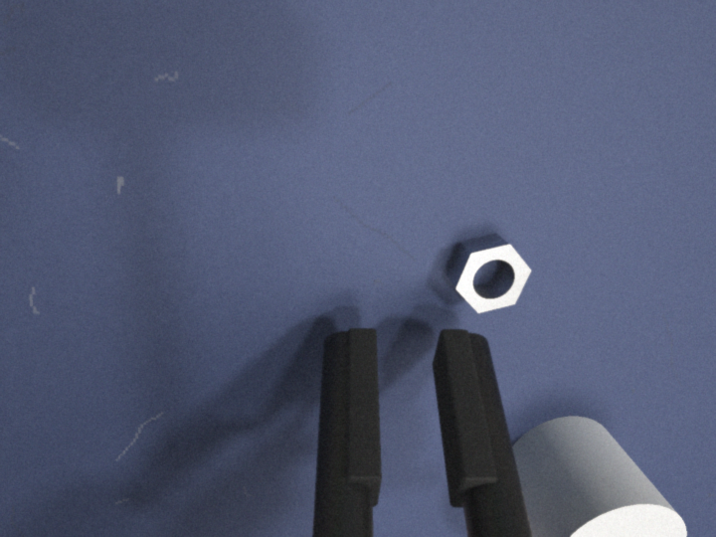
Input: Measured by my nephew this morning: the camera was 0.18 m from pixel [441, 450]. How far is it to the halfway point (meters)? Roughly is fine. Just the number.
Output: 0.09
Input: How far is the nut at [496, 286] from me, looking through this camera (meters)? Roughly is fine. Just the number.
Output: 0.15
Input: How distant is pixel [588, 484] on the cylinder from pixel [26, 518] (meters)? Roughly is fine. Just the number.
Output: 0.19
